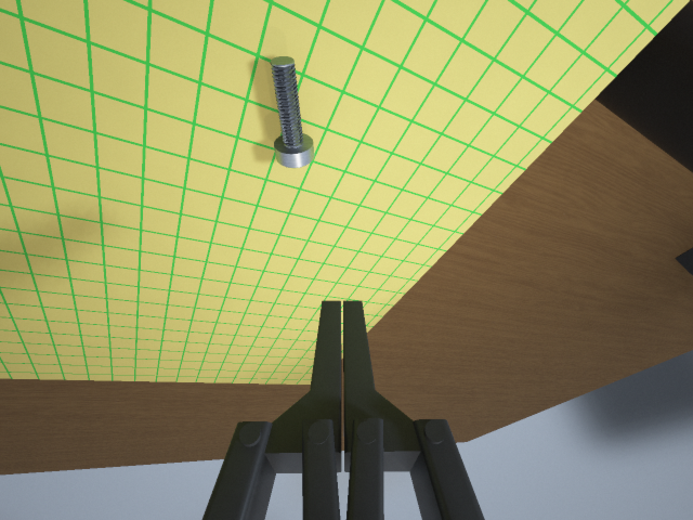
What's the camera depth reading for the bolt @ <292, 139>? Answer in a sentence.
Seen from the camera, the bolt @ <292, 139> lies at a depth of 18.8 centimetres.
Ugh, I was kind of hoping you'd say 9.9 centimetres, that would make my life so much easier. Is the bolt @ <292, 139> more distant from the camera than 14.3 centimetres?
yes
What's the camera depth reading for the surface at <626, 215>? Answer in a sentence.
The depth at the surface at <626, 215> is 148.2 centimetres.
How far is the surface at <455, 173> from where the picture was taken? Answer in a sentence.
The surface at <455, 173> is at a depth of 24.4 centimetres.
